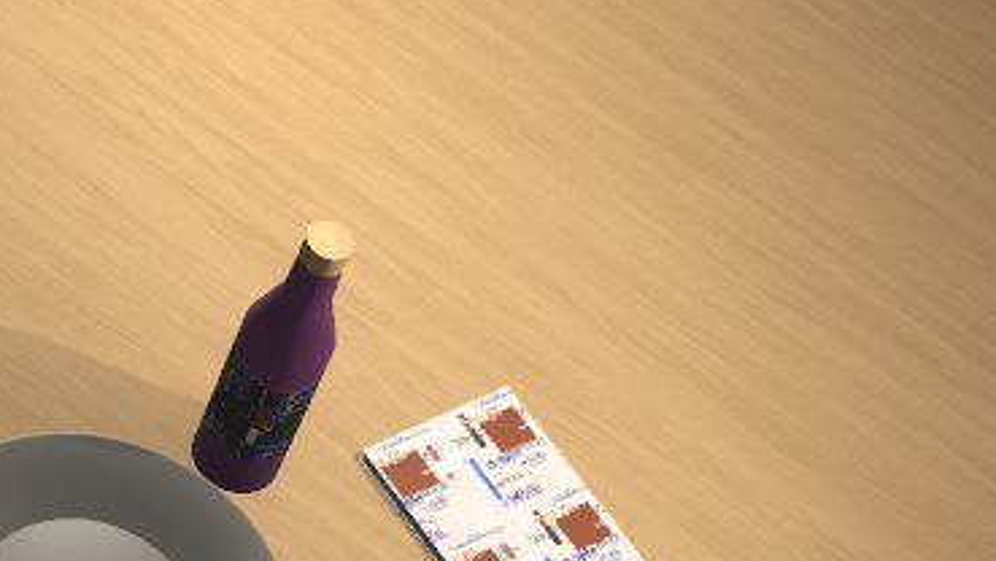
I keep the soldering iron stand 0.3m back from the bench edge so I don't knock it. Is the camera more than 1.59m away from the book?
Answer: yes
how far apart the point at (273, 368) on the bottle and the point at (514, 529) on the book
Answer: 0.23m
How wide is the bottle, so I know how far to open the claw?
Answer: 0.06m
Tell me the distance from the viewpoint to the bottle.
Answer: 1.88m
